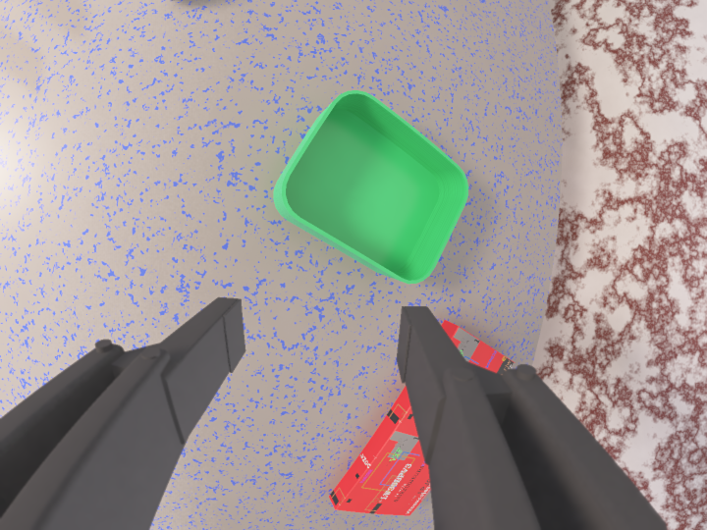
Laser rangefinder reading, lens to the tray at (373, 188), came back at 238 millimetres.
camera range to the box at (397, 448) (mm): 261
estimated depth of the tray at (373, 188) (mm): 238
